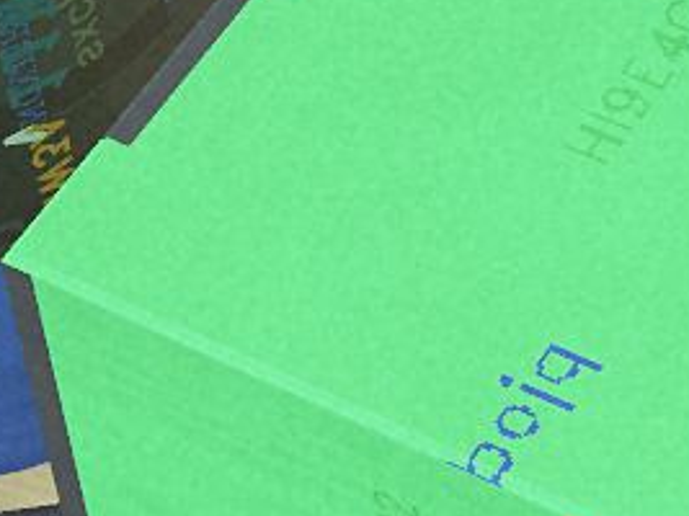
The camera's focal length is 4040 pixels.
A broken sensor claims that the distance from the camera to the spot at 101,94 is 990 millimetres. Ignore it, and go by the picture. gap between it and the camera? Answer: 469 millimetres
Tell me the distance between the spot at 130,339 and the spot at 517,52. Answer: 36 millimetres
